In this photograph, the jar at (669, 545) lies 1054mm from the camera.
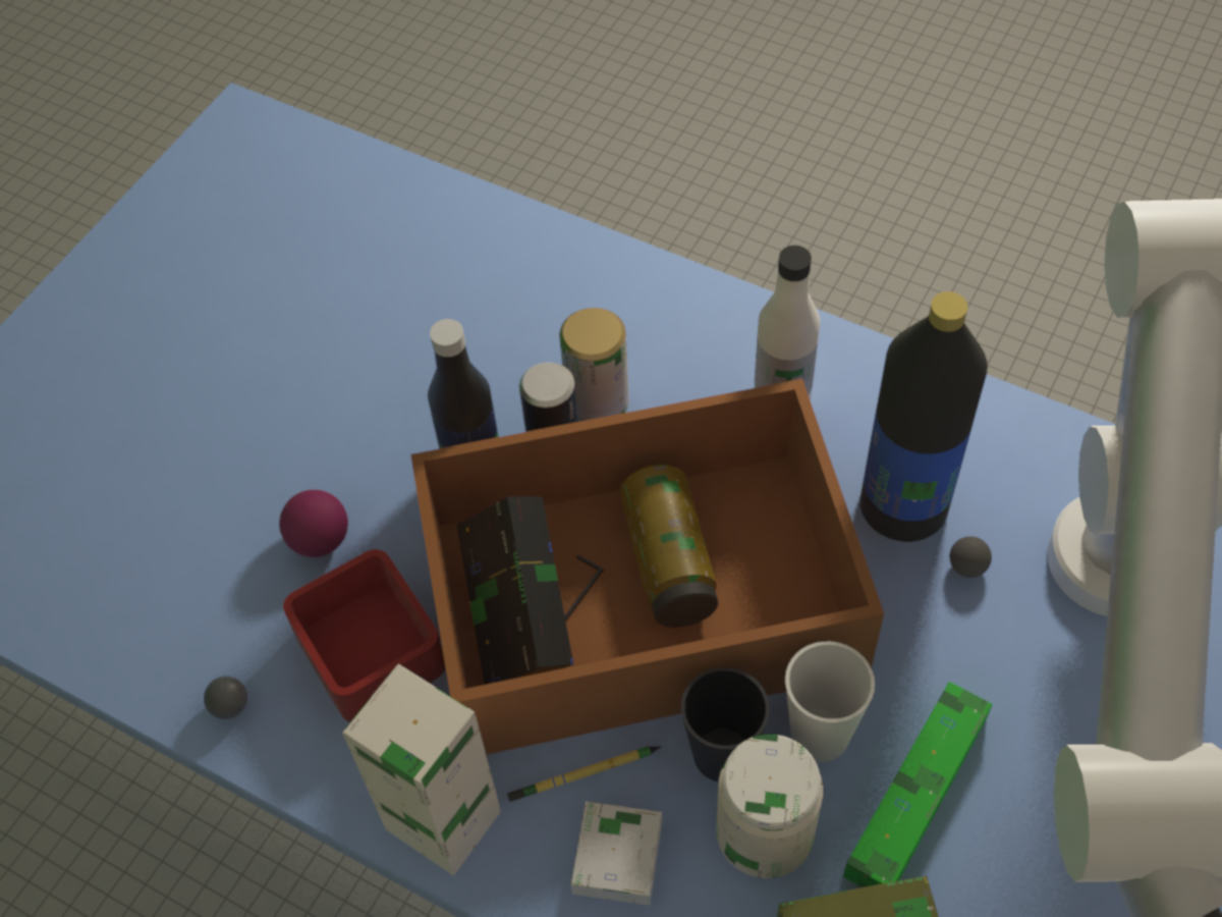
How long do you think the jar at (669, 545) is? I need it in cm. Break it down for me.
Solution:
Depth ≈ 105.4 cm (your figure)
Edges: (646, 466), (690, 625)
Size in the image = sqrt((690 - 646)^2 + (625 - 466)^2) = 165 px
Focal length ≈ 1540 px
Physical size = depth * size in the image / focal length = 105.4 * 165 / 1540 = 11.3 cm
